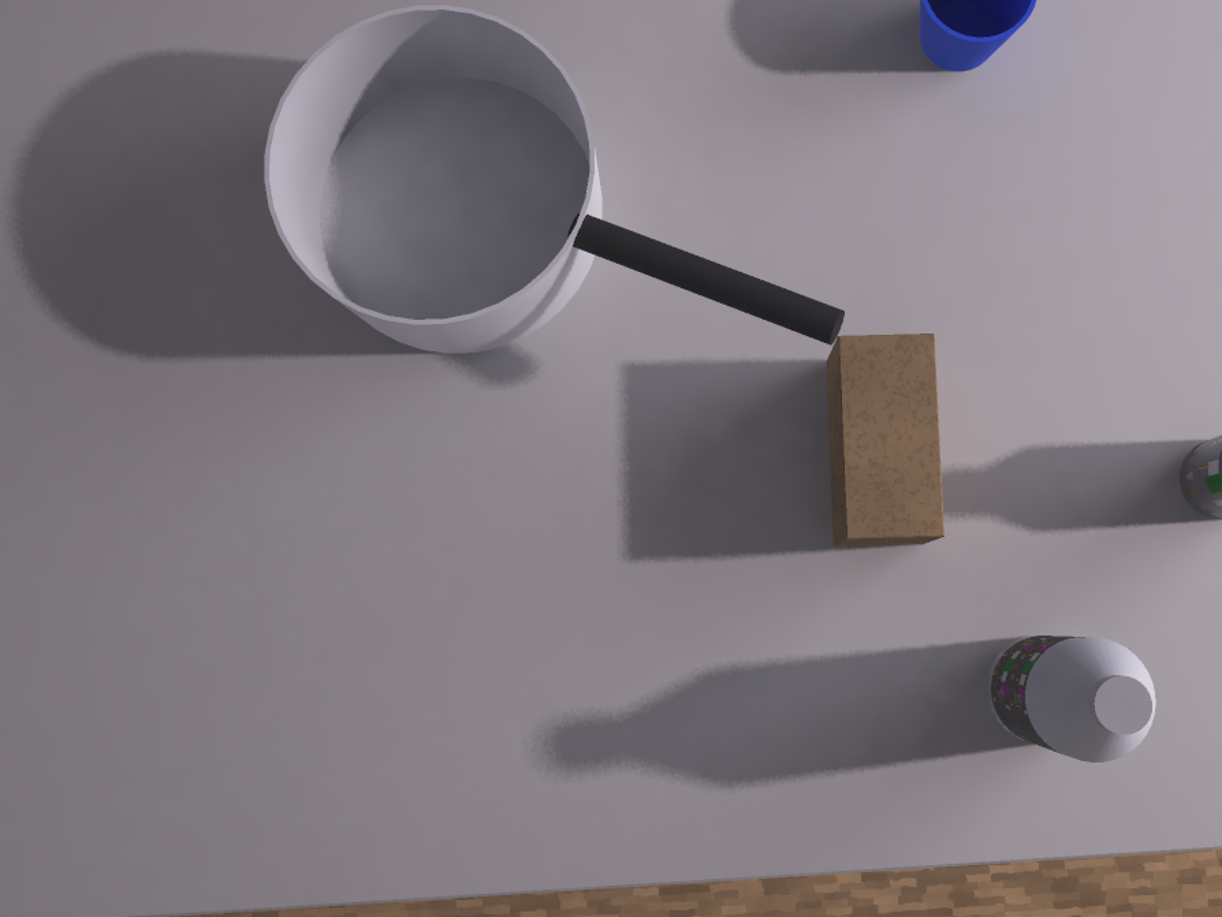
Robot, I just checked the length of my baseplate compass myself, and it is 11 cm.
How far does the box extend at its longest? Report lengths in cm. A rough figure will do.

13 cm.

